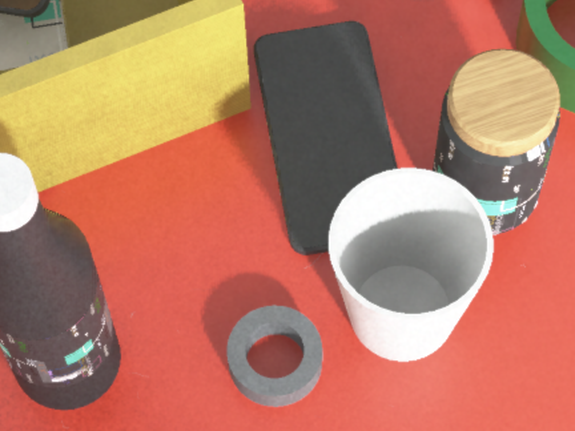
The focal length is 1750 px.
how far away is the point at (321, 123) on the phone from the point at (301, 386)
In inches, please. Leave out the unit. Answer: 6.5
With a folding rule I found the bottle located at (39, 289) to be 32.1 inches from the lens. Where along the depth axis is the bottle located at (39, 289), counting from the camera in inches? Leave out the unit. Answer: 32.1
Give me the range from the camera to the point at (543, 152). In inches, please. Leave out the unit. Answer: 35.8
